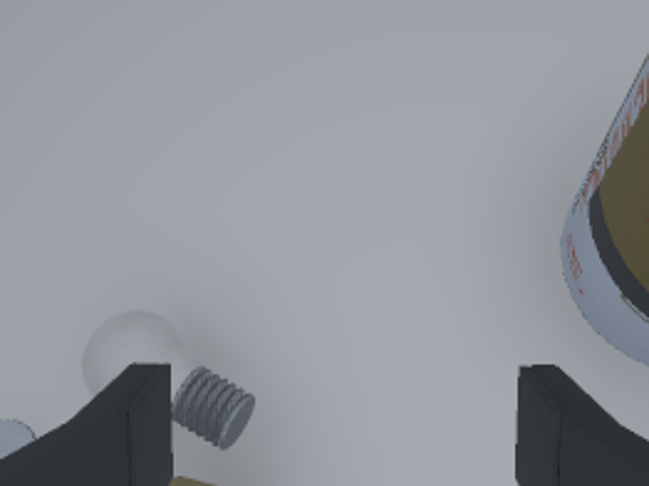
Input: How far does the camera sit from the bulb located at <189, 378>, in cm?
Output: 19.7
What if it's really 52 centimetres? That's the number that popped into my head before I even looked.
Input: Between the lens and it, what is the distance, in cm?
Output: 19.7
